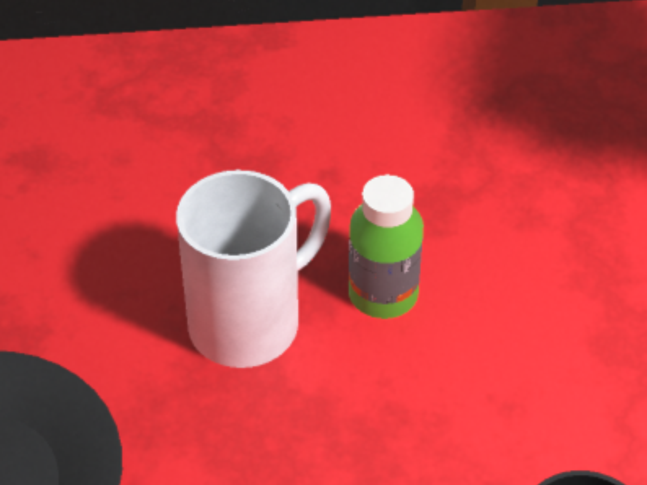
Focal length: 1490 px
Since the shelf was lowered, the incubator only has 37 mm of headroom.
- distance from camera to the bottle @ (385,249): 892 mm
